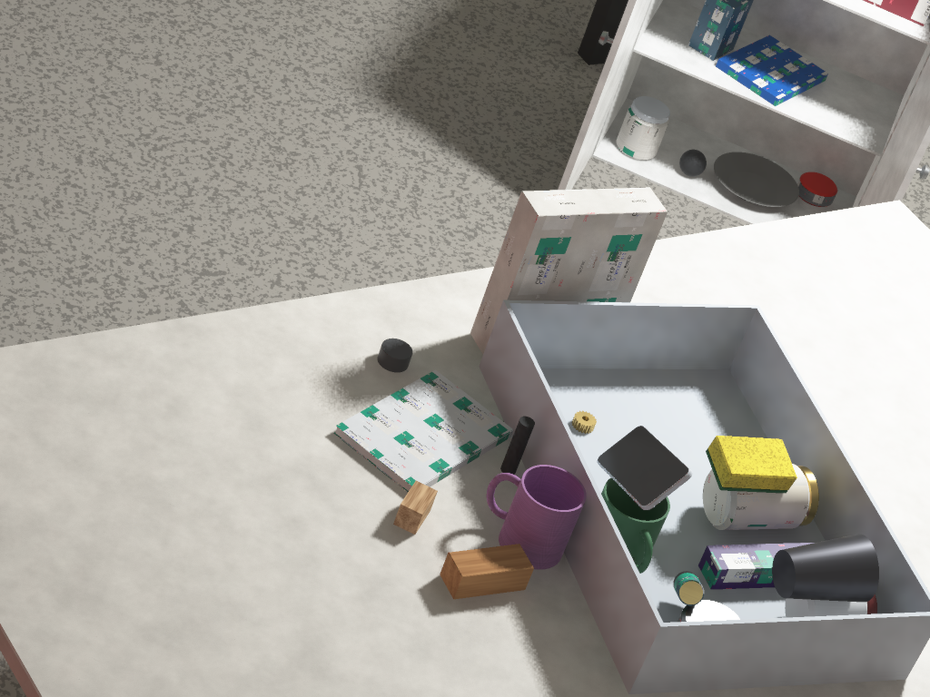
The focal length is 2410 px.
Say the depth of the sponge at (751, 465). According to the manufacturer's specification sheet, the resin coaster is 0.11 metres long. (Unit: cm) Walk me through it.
Actual span ≈ 11.1 cm
Opposite edges: (710, 462), (792, 466)
Apparent span = sqrt((792 - 710)^2 + (466 - 462)^2) = 82 px
Depth = focal length * actual span / apparent span = 2410 * 11.1 / 82 = 326.2 cm
